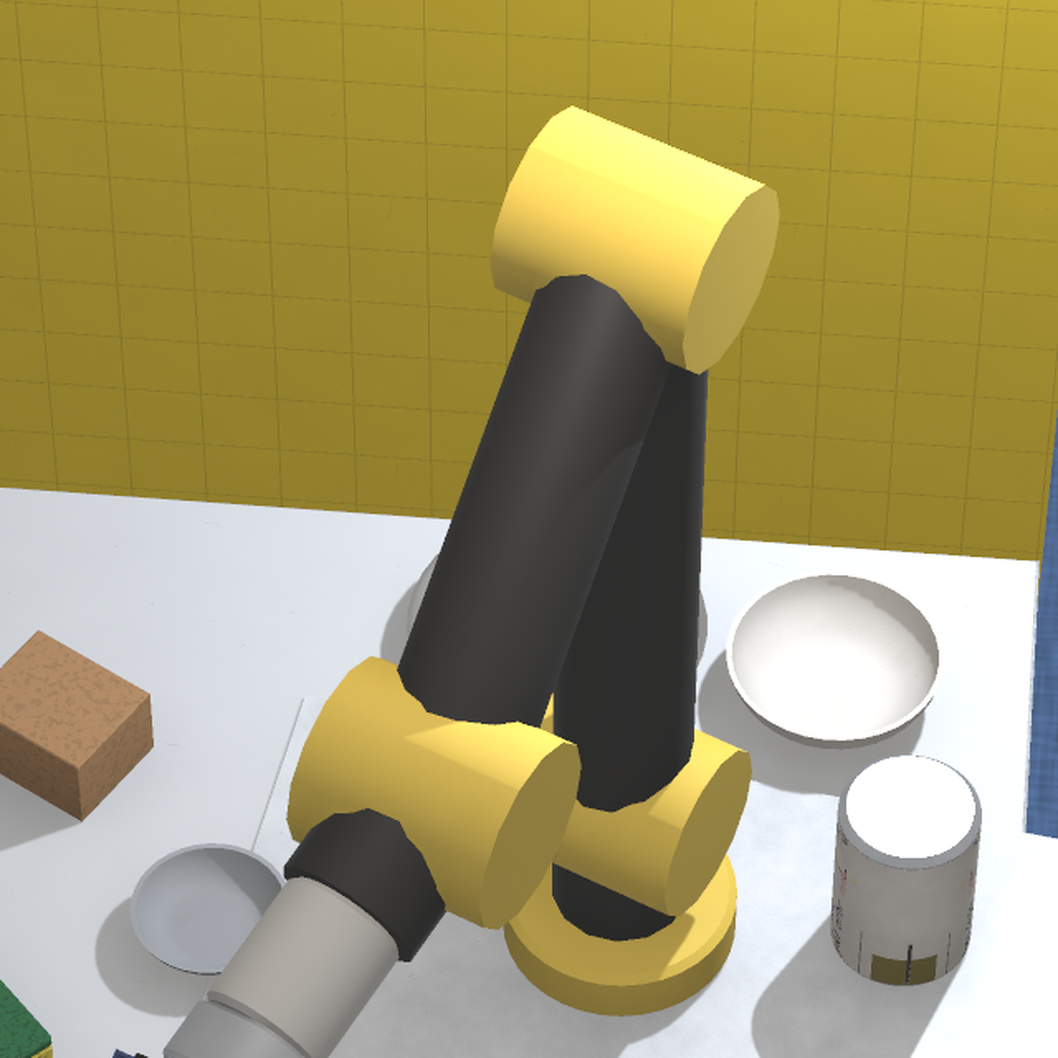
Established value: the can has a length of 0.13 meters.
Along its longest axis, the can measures 0.13 meters.
